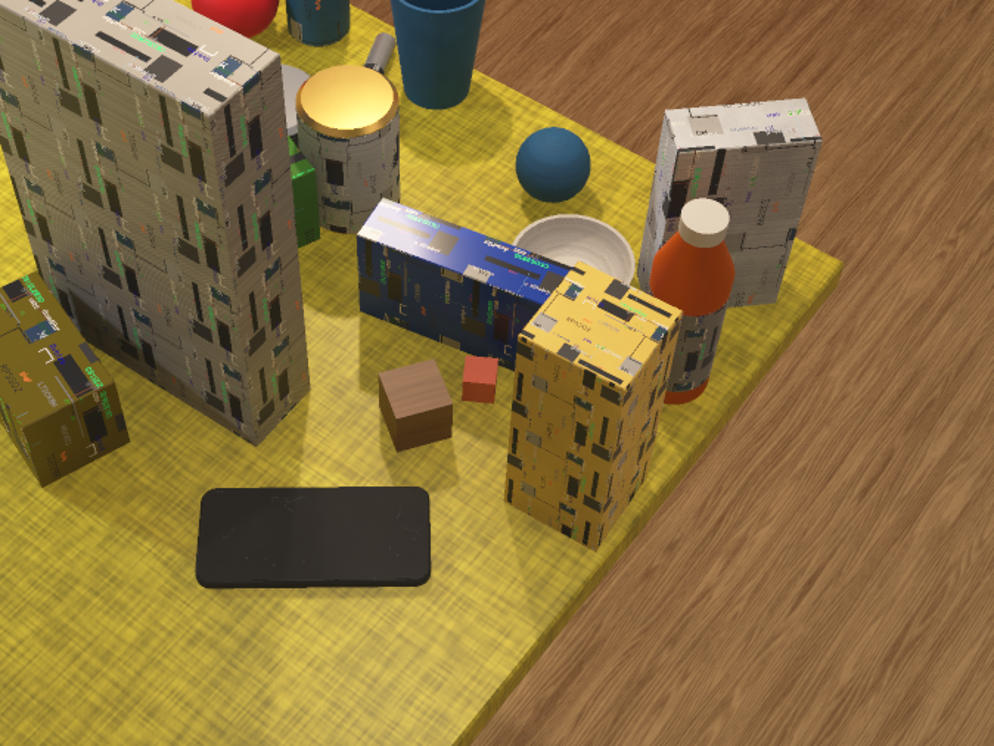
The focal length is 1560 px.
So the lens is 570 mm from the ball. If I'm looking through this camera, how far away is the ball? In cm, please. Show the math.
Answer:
Depth = 57.0 cm (as stated)
No estimate is needed, so the answer is 57.0 cm.
